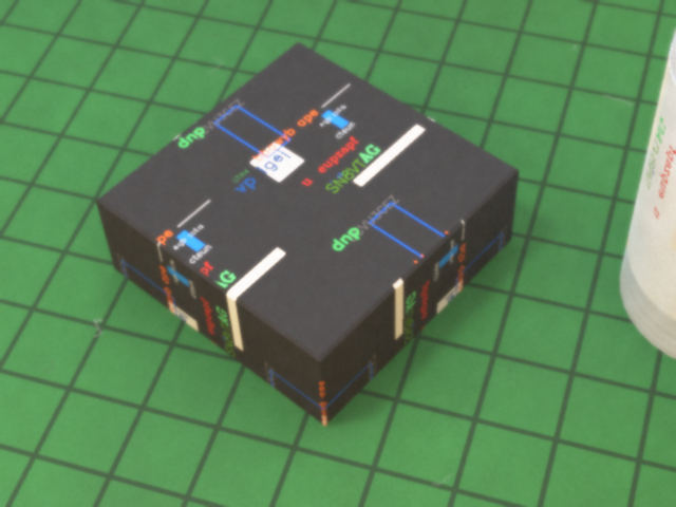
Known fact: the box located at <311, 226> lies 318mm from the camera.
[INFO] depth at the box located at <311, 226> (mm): 318
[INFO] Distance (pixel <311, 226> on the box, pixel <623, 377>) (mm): 87
